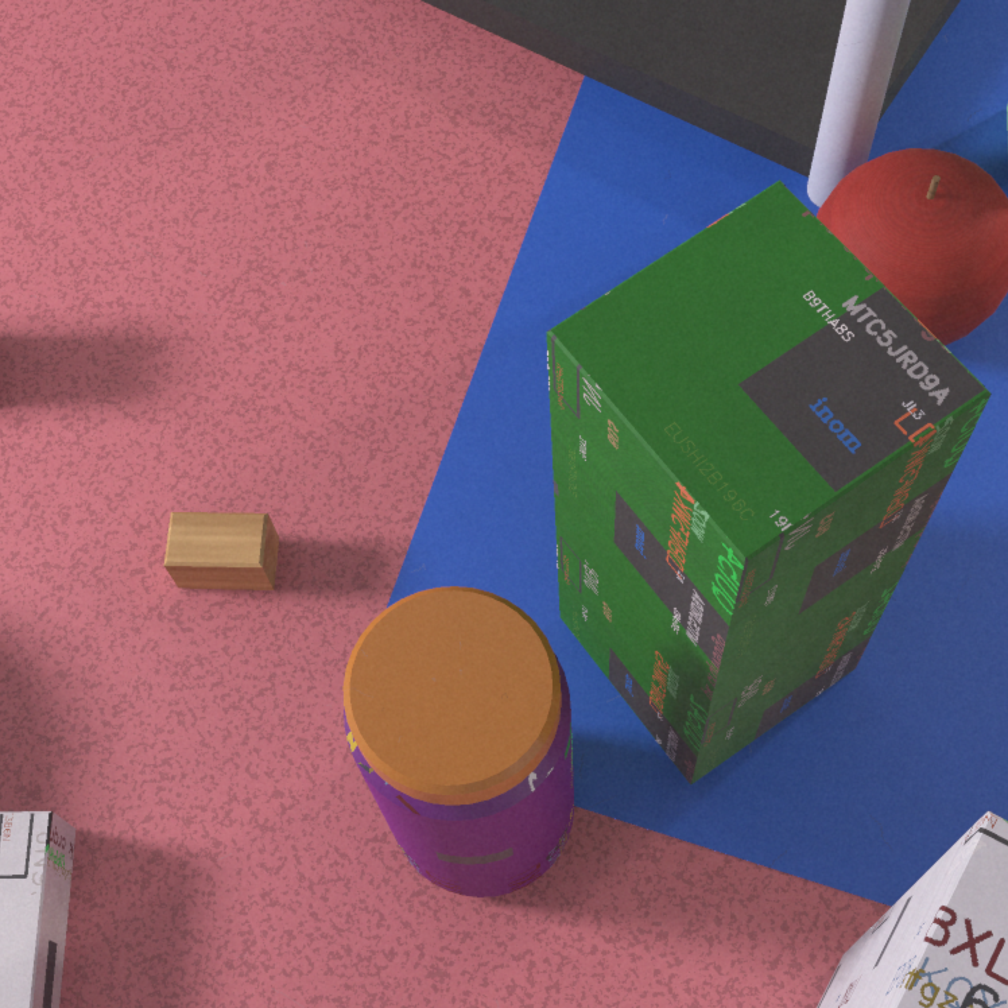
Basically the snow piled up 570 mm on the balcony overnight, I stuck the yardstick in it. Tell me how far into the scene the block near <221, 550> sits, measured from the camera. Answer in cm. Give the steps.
Actual span ≈ 3.9 cm
Edge pixels: (166, 549), (277, 552)
Span in the image = √((277 − 166)² + (552 − 549)²) = 111 px
Focal length ≈ 1560 px
Depth = focal length × actual span ÷ span in the image = 1560 × 3.9 ÷ 111 = 54.8 cm
